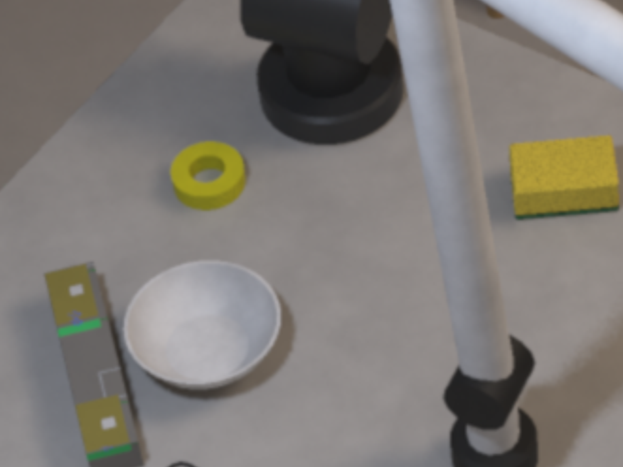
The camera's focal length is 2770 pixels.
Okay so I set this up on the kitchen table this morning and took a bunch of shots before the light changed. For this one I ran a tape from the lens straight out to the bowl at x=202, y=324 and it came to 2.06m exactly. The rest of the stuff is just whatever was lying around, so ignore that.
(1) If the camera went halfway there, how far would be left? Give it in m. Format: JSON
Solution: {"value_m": 1.03}
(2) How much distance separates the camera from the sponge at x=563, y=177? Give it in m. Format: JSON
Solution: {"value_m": 2.08}
